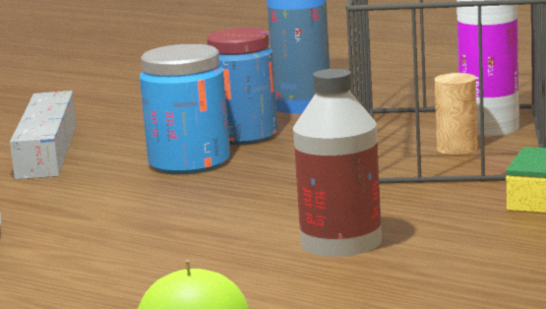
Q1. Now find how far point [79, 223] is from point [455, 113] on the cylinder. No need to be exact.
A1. 15 inches

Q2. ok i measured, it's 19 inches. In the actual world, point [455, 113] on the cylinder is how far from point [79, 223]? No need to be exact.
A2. 19 inches

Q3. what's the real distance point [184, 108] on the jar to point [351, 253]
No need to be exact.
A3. 14 inches

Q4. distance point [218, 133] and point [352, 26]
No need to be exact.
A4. 9 inches

